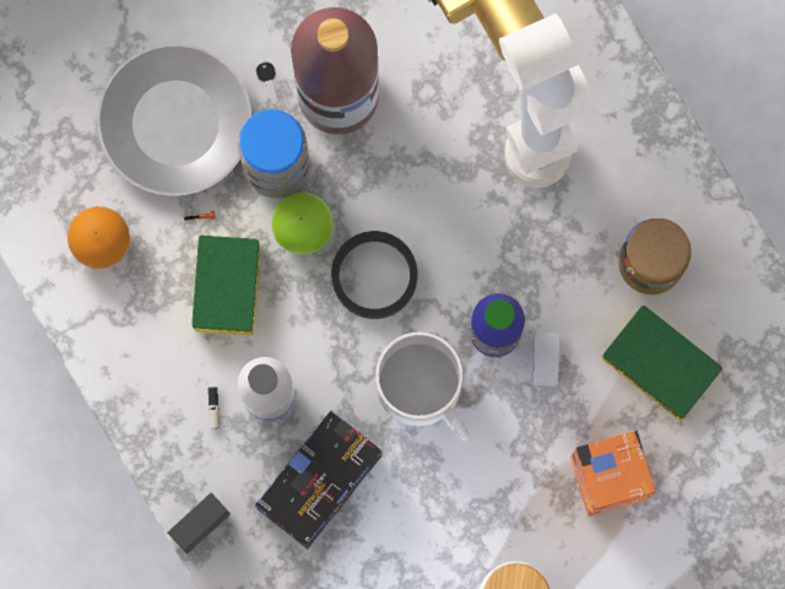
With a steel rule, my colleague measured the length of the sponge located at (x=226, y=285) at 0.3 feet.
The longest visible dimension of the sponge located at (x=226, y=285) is 0.3 feet.
